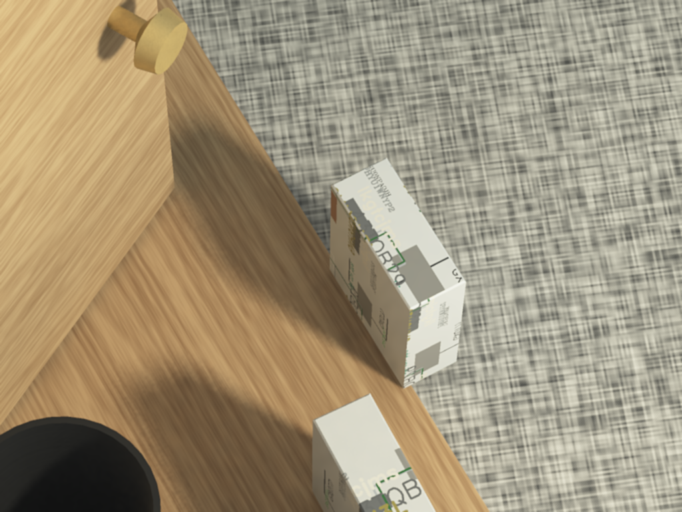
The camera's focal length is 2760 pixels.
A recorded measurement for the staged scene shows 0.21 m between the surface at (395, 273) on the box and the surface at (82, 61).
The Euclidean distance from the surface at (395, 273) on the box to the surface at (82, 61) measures 0.21 m.
